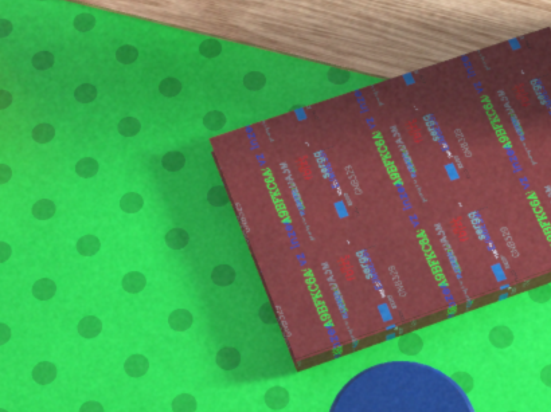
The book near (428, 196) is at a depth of 80 cm.
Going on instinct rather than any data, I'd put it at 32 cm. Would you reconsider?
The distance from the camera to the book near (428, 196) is 80 cm.
